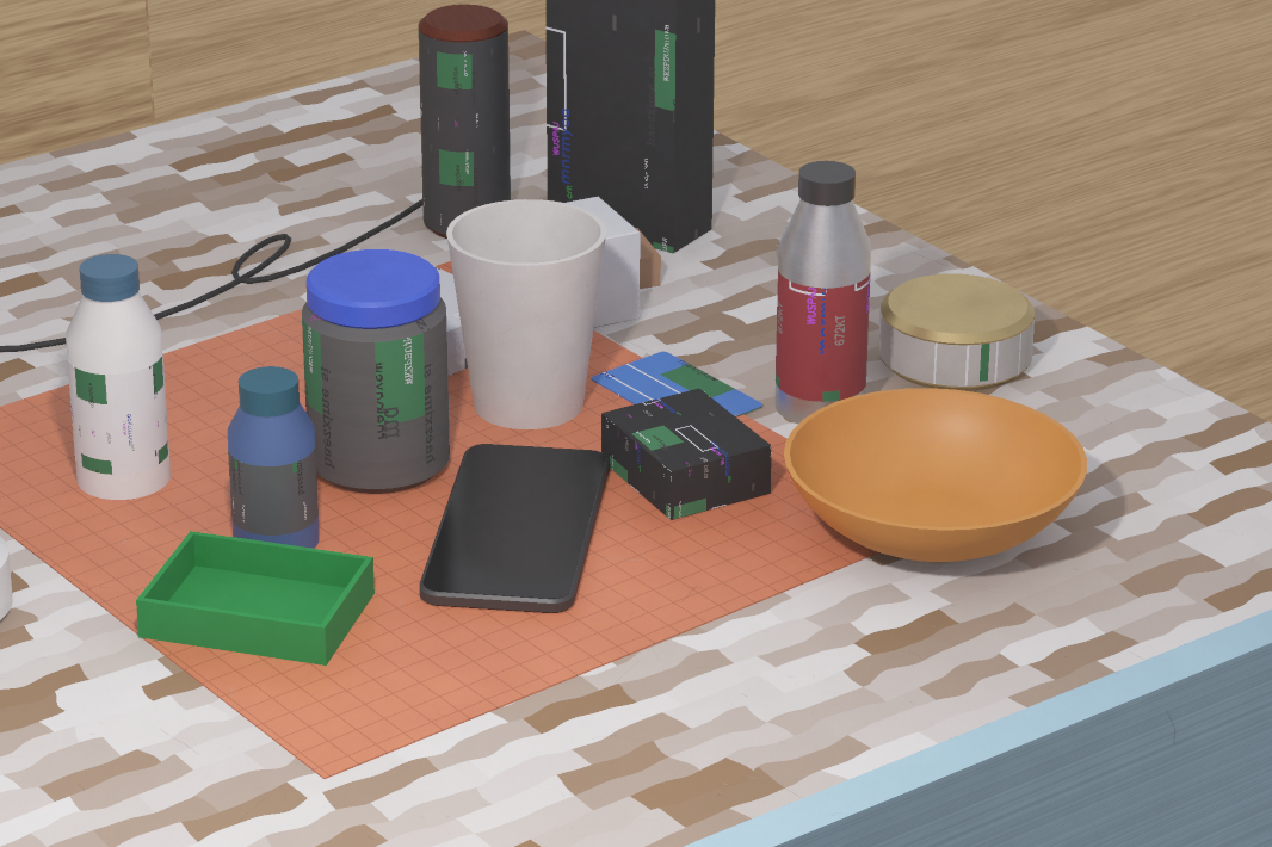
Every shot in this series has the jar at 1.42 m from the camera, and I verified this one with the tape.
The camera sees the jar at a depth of 1.42 m.
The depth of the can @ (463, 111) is 1.64 m.
